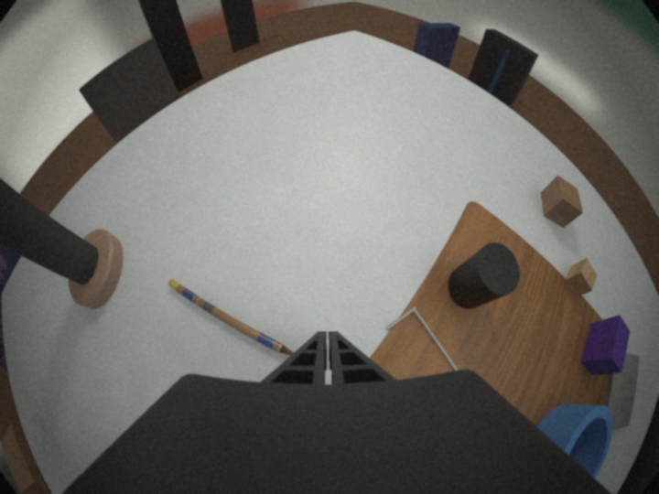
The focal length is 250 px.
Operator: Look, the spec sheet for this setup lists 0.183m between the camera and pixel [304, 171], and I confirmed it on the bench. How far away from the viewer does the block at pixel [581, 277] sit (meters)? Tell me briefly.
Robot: Depth: 0.124m.
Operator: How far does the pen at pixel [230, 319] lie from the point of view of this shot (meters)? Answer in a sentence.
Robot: The camera is 0.133m from the pen at pixel [230, 319].
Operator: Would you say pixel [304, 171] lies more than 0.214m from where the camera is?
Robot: no
